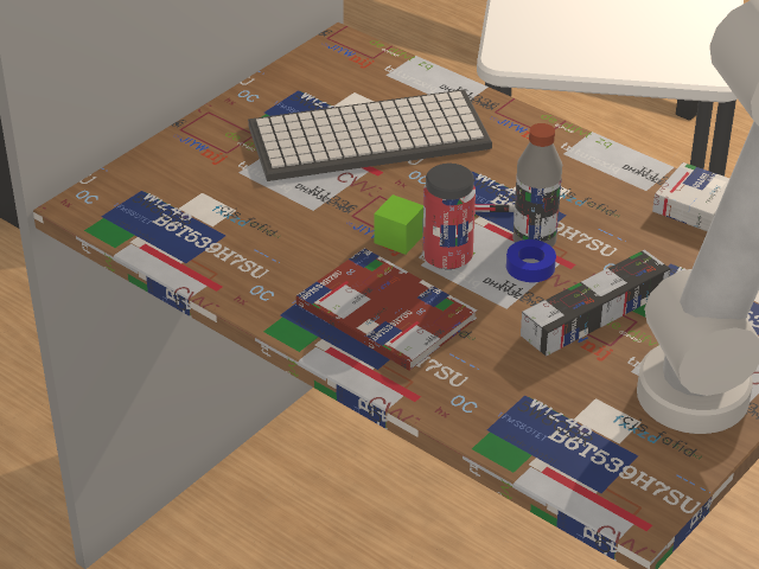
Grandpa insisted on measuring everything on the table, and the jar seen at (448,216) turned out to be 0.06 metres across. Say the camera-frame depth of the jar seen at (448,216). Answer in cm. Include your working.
Real size ~ 6.0 cm (given)
Edges: (424, 215), (474, 216)
Size in the image = sqrt((474 - 424)**2 + (216 - 215)**2) = 50 px
Focal length ~ 1720 px
Depth = focal length * real size / size in the image = 1720 * 6.0 / 50 = 206.4 cm
